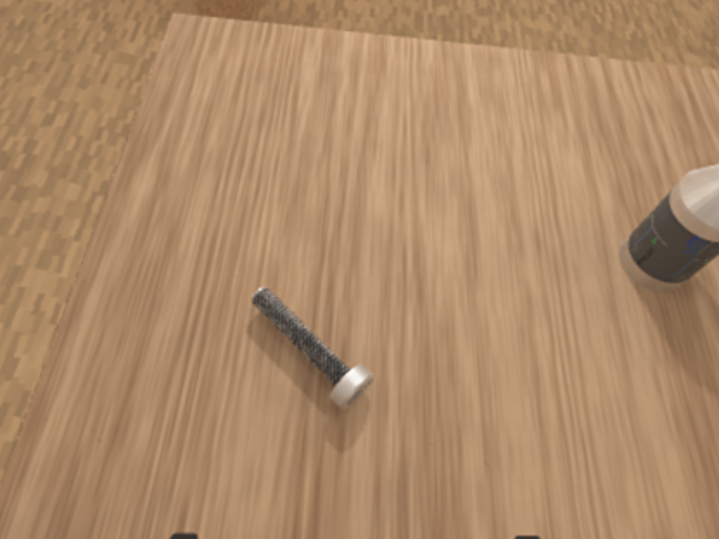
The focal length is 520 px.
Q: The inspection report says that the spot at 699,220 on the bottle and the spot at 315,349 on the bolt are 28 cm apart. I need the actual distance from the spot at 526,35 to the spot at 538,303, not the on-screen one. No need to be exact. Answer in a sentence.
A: The Euclidean distance from the spot at 526,35 to the spot at 538,303 measures 168 cm.
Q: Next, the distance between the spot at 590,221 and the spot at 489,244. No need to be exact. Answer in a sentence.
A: The distance from the spot at 590,221 to the spot at 489,244 is 10 cm.
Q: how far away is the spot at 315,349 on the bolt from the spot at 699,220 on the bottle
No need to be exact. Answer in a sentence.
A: From the spot at 699,220 on the bottle to the spot at 315,349 on the bolt it is 28 cm.
